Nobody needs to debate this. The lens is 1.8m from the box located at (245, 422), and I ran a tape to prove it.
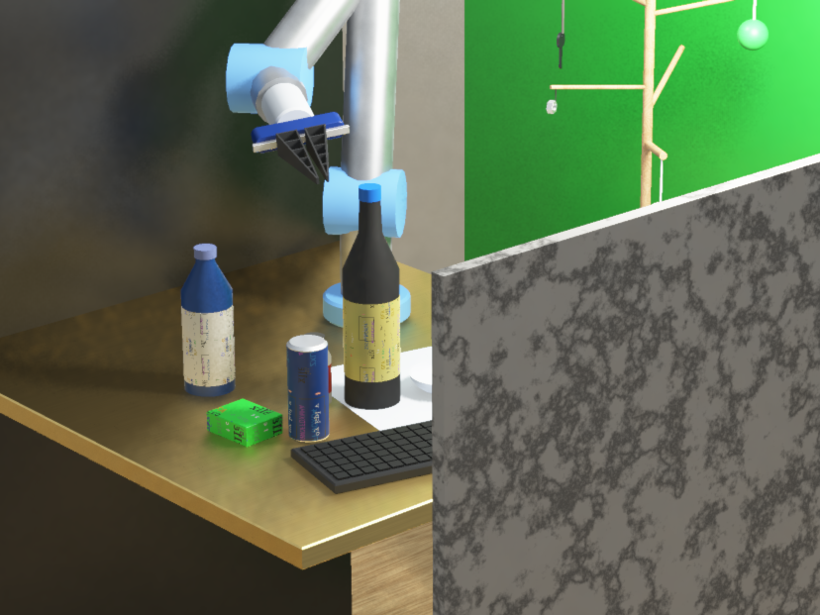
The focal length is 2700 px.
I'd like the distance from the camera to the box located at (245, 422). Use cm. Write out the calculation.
Distance from the camera: about 180.0 cm (as stated)
There's nothing to calculate: the depth is 180.0 cm.
